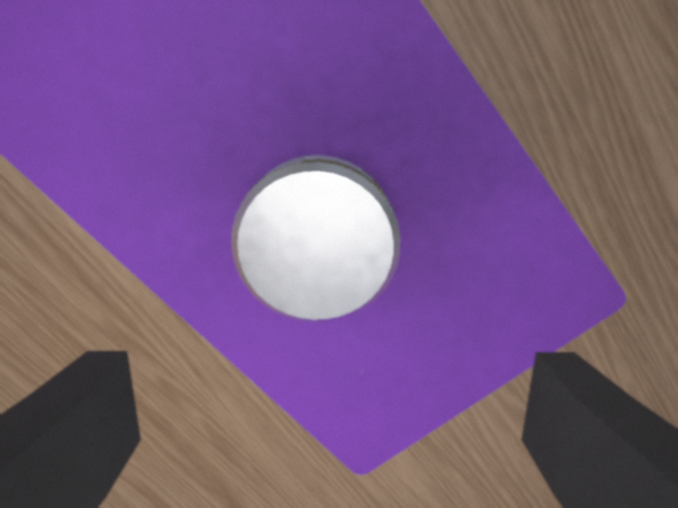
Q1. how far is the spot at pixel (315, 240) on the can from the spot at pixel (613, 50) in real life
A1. About 17.6 cm

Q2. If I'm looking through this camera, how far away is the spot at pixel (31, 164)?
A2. About 23.2 cm

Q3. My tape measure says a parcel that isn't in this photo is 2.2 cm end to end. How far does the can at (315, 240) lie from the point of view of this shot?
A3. About 21 cm

